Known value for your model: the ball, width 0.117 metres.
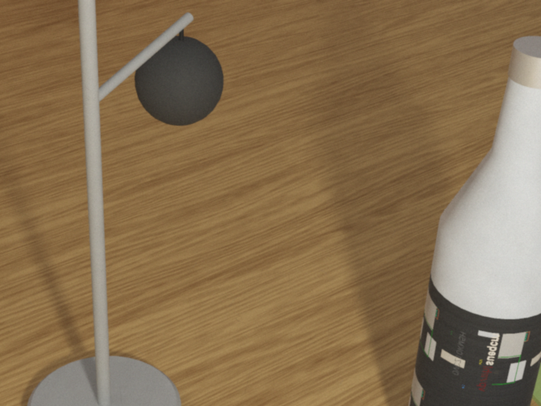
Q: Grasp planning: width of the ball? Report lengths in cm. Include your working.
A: Actual size ~ 11.7 cm (as stated)
Answer: 11.7 cm
